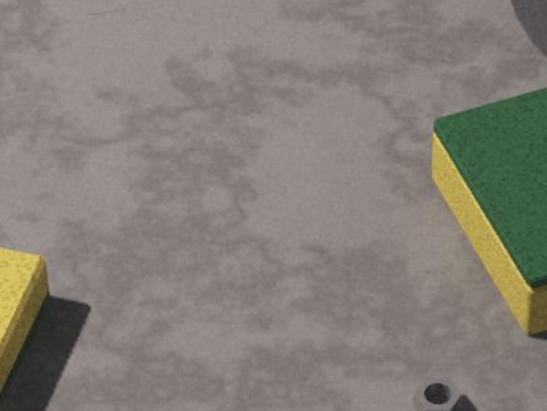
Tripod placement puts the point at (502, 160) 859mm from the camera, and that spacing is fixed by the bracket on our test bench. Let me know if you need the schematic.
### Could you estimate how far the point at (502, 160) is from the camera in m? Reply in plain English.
The camera is 0.859 meters from the point at (502, 160).

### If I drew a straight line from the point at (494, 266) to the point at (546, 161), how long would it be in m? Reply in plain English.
It comes to 0.043 meters.

